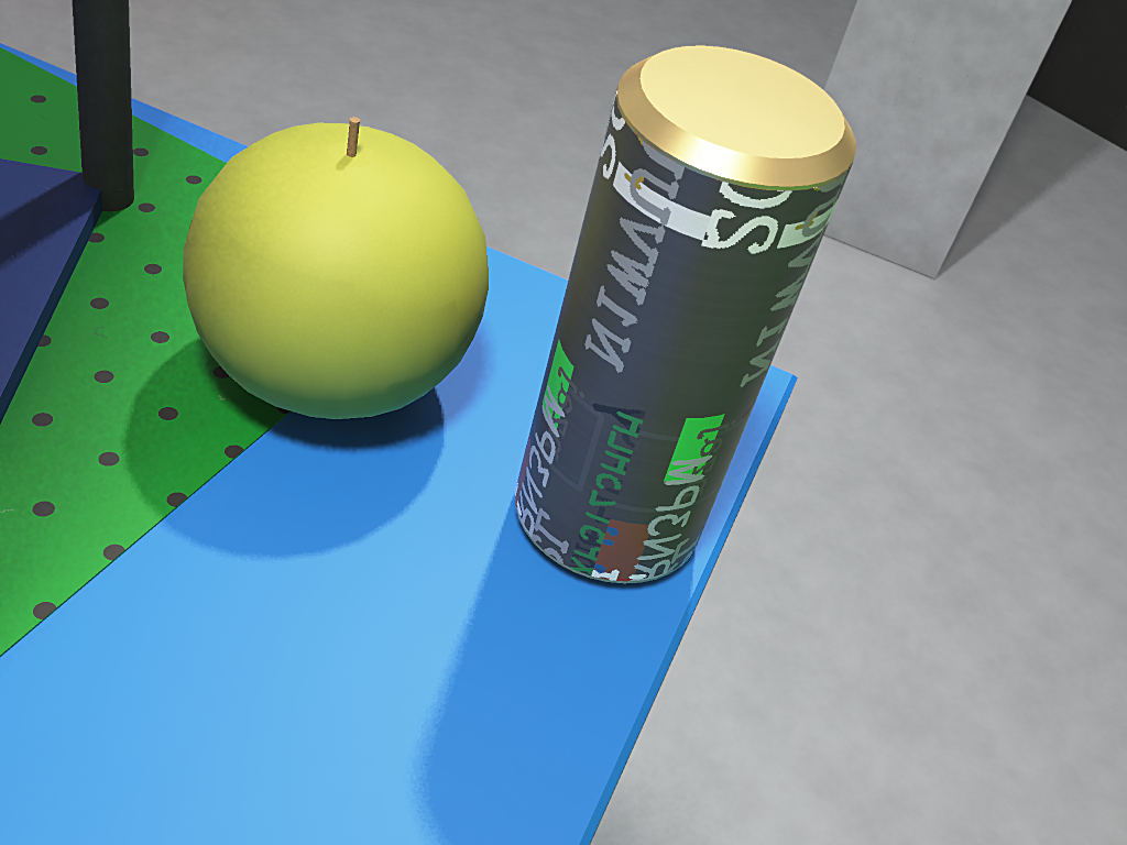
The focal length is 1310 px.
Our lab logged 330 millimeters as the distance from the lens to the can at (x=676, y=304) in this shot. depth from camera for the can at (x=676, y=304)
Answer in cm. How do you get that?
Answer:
Distance from the camera = 33.0 cm (from the question)
There's nothing to calculate: the depth is 33.0 cm.
